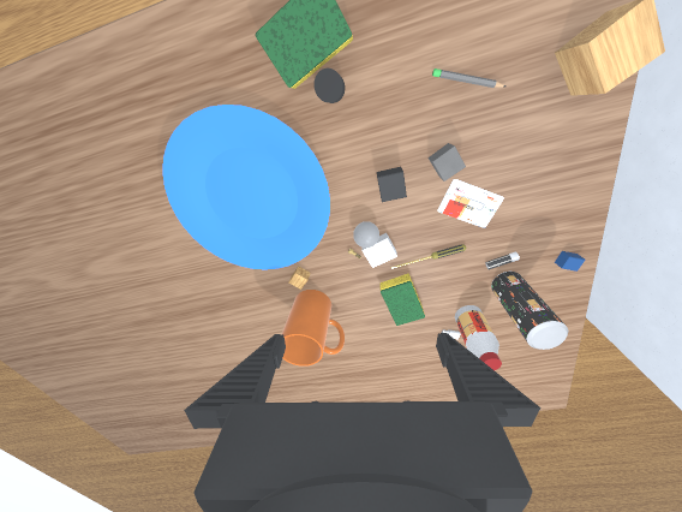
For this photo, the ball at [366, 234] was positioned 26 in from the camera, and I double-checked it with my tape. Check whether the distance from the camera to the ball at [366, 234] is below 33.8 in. yes
